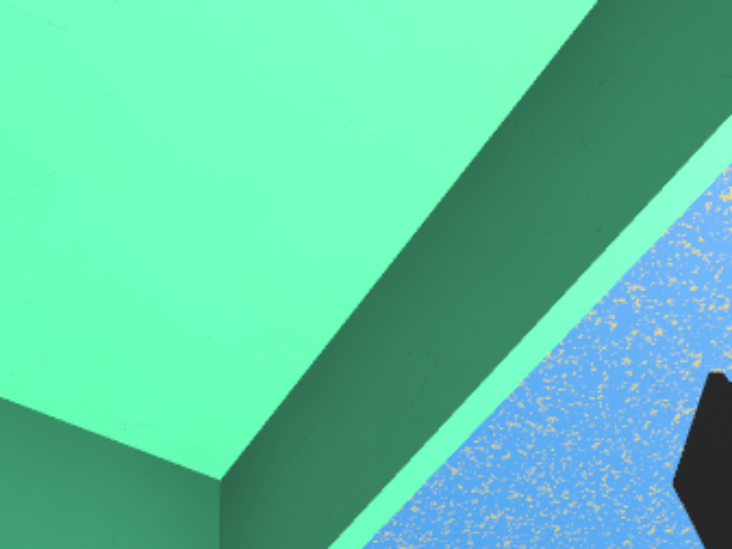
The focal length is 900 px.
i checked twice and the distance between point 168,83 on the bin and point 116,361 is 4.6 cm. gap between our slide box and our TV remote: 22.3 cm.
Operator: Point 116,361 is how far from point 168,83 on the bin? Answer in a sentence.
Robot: The answer is 4.6 cm.
